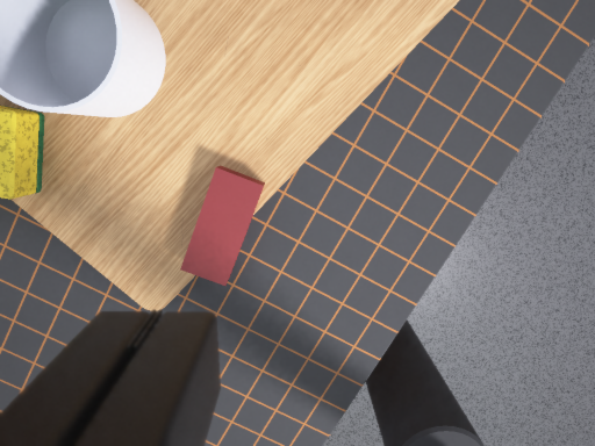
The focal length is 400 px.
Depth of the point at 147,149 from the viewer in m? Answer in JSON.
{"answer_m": 0.323}
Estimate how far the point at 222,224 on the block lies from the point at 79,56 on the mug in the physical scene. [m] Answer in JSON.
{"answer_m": 0.166}
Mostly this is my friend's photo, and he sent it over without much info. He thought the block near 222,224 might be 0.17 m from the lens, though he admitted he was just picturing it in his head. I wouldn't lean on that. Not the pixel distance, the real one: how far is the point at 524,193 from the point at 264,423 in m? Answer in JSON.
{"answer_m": 0.893}
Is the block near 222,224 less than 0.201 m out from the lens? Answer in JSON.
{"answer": false}
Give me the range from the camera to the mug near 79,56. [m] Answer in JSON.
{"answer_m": 0.303}
